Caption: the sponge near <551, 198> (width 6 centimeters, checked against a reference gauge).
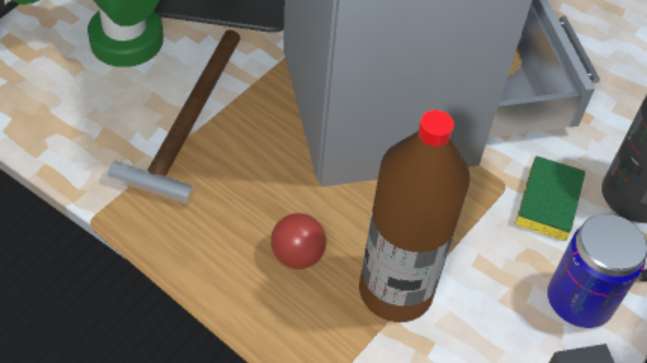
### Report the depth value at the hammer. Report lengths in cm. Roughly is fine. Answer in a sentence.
In camera coordinates, the hammer has a depth of 116 centimeters.

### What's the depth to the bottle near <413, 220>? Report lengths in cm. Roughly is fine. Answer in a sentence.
The bottle near <413, 220> is at a depth of 86 centimeters.

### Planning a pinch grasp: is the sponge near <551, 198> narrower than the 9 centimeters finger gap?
yes

